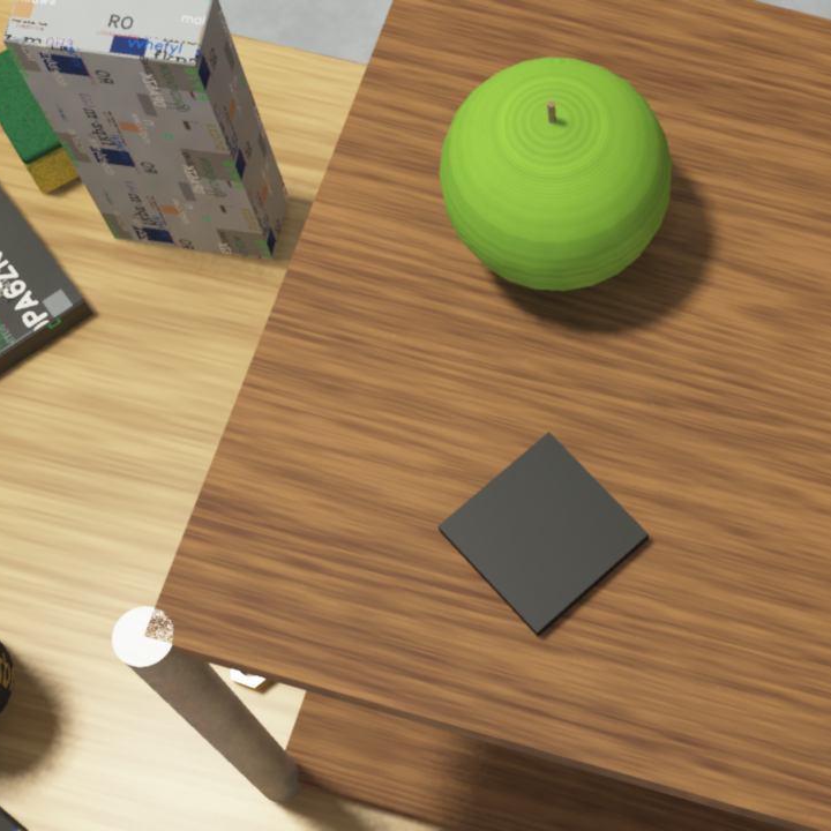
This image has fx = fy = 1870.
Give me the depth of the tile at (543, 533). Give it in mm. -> 609
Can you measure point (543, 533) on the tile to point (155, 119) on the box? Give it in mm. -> 320
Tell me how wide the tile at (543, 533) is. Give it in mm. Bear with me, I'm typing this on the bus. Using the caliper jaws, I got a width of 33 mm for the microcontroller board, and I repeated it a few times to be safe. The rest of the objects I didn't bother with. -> 48
